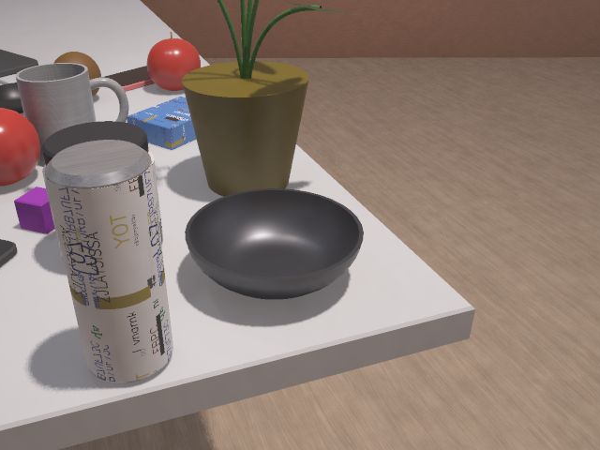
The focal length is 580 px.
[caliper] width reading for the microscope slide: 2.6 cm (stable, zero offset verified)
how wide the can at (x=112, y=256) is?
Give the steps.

Depth ≈ 30.9 cm
Endpoints: (65, 267), (162, 255)
Size in the image = √((162 - 65)² + (267 - 255)²) = 98 px
True size = depth · size in the image / focal length = 30.9 · 98 / 580 = 5.2 cm
